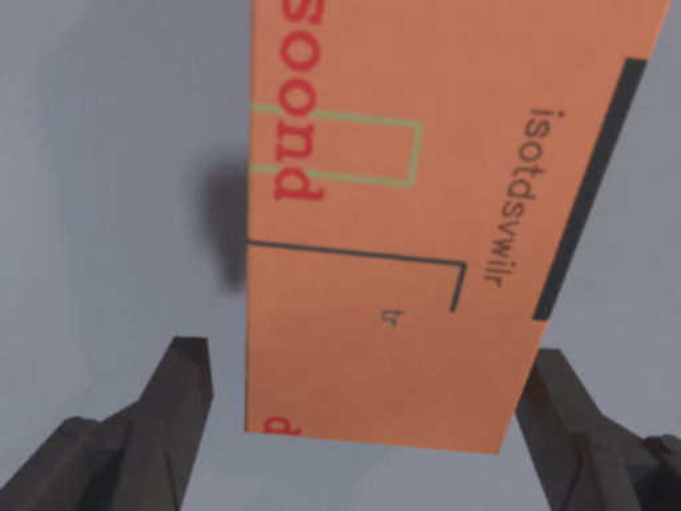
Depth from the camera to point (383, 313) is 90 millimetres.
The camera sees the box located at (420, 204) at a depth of 80 millimetres.
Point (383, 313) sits 90 millimetres from the camera.
